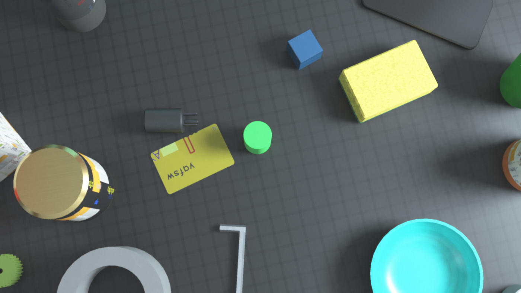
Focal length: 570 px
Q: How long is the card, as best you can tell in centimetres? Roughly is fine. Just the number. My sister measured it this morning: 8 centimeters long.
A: 8
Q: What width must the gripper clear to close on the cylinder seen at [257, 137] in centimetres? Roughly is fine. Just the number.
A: 3
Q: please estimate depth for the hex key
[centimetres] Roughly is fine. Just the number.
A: 61
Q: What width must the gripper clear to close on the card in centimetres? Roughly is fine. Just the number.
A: 5
